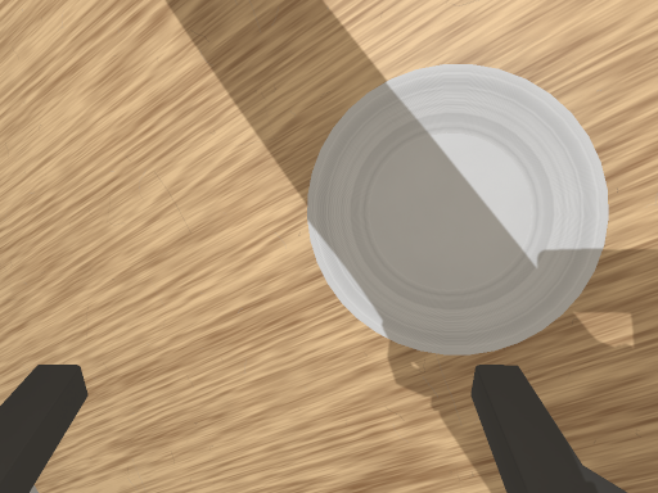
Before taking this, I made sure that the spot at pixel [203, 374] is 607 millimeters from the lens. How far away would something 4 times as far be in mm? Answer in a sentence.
That comes to 2428 millimeters.
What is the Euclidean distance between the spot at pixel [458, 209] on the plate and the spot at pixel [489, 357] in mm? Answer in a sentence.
The spot at pixel [458, 209] on the plate and the spot at pixel [489, 357] are 151 millimeters apart.
